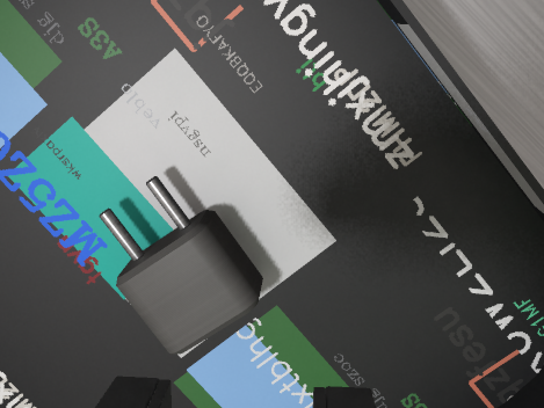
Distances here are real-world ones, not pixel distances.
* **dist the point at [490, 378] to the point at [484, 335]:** 1.7 cm
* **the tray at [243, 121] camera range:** 22.1 cm
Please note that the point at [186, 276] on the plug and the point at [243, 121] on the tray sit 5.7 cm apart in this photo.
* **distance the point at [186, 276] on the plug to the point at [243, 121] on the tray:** 5.7 cm
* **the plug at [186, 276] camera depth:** 22.2 cm
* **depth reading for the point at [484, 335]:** 25.1 cm
